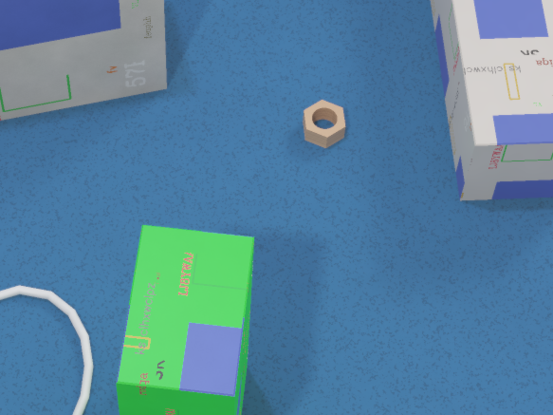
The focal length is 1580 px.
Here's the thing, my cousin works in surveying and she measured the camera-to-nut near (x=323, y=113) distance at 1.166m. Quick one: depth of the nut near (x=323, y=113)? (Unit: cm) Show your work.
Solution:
Depth = 116.6 cm (from the question)
No estimate is needed, so the answer is 116.6 cm.
